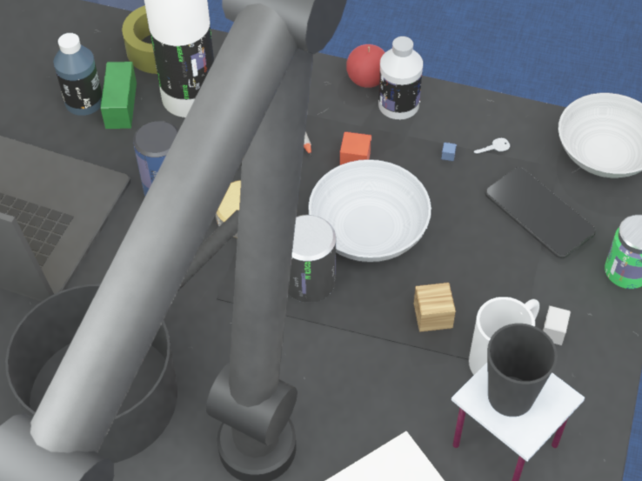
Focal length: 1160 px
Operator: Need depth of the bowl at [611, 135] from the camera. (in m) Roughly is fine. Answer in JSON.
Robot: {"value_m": 1.8}
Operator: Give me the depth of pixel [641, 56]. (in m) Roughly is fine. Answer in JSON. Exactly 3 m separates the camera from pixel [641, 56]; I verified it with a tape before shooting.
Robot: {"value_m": 3}
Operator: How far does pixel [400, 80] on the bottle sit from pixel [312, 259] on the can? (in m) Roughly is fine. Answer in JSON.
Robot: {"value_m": 0.4}
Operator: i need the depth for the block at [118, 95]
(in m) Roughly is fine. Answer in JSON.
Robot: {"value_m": 1.8}
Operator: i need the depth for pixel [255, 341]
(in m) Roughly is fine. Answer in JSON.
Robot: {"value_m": 1.3}
